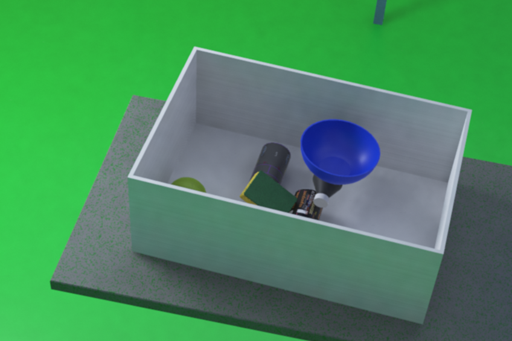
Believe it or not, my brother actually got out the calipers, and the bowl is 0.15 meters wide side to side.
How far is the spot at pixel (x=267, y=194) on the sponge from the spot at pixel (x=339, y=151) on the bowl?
Approximately 0.17 meters

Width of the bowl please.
0.15 meters

